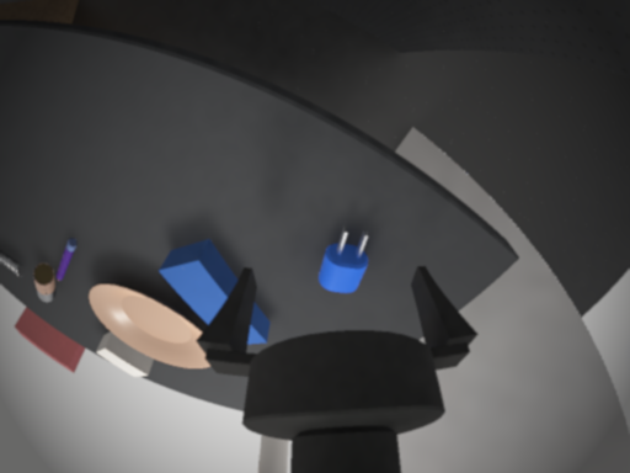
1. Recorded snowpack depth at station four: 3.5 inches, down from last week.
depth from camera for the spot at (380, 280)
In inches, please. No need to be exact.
about 8 inches
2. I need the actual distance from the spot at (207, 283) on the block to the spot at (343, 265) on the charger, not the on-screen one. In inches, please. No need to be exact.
about 4 inches
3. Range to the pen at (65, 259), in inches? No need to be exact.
about 7 inches
